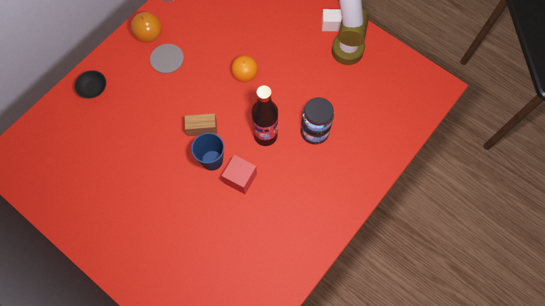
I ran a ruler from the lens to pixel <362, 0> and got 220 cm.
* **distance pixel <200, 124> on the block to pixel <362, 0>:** 129 cm
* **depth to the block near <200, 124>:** 121.4 cm
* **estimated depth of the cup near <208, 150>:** 123 cm
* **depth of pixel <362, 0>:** 220 cm
